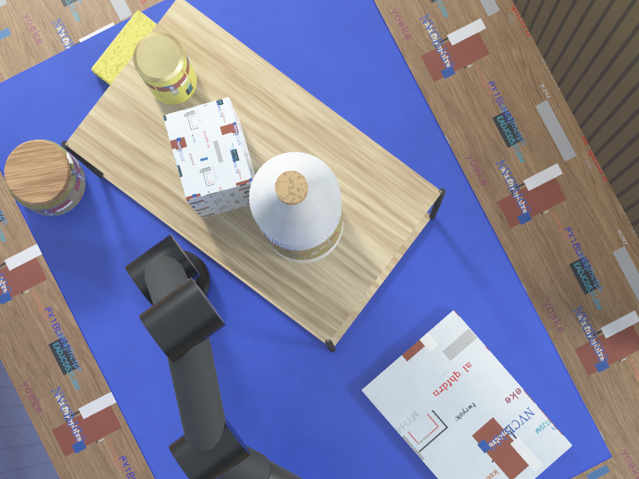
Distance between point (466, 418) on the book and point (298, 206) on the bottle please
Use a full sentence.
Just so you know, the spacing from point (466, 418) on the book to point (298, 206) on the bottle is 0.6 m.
Point (466, 418) on the book and point (298, 206) on the bottle are 0.6 m apart.

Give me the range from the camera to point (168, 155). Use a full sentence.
The range from the camera to point (168, 155) is 1.8 m.

